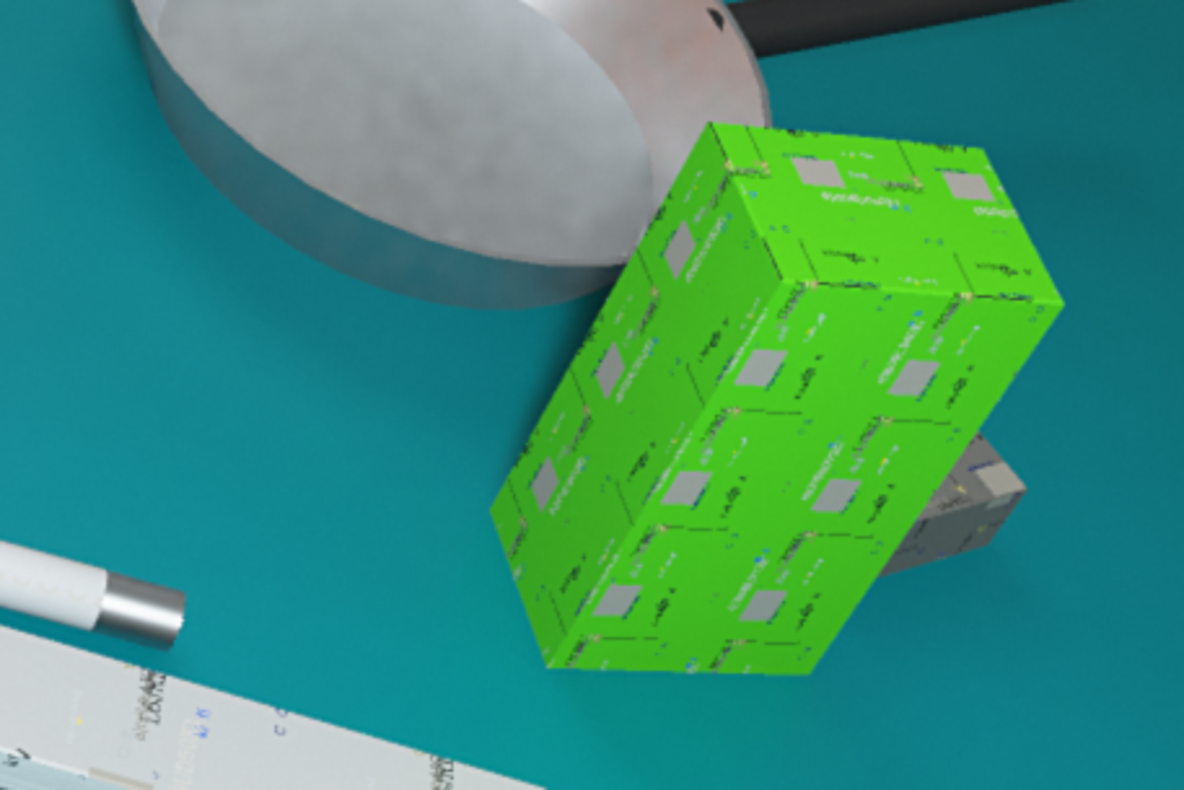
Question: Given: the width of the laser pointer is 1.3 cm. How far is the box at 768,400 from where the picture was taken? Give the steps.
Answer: Real span ≈ 11.3 cm
Endpoints: (598, 314), (928, 500)
Span in the image = sqrt((928 - 598)^2 + (500 - 314)^2) = 379 px
Focal length ≈ 3490 px
Distance = focal length * real span / span in the image = 3490 * 11.3 / 379 = 104.1 cm
